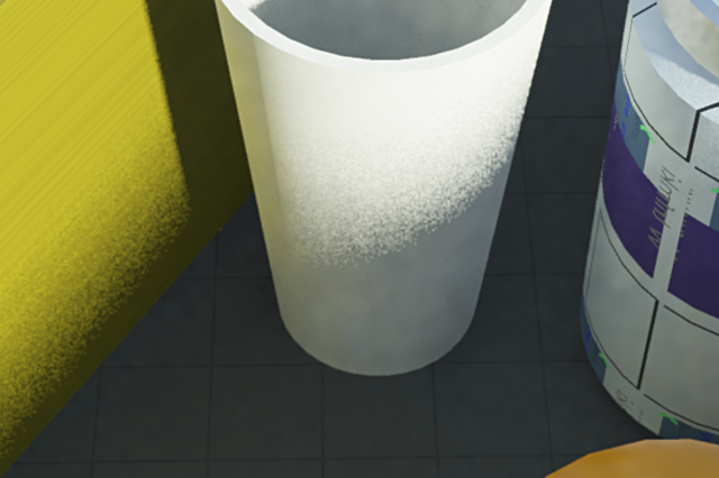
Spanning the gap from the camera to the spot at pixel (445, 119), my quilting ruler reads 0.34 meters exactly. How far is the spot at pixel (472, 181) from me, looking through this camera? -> Approx. 0.36 meters.
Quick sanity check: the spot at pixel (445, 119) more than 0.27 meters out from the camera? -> Yes.
